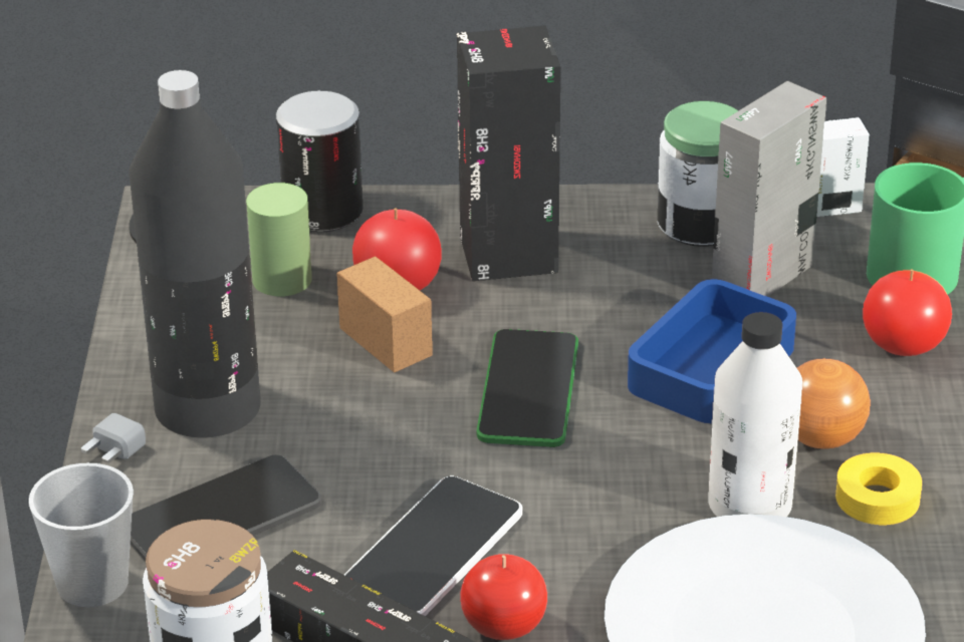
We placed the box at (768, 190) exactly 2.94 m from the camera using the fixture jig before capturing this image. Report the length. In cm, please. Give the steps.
Distance from the camera ≈ 294.0 cm (as stated)
Edges: (758, 293), (775, 88)
Size in pixels = sqrt((775 - 758)^2 + (293 - 88)^2) = 206 px
Focal length ≈ 2530 px
Actual size = distance from the camera * size in pixels / focal length = 294.0 * 206 / 2530 = 23.9 cm
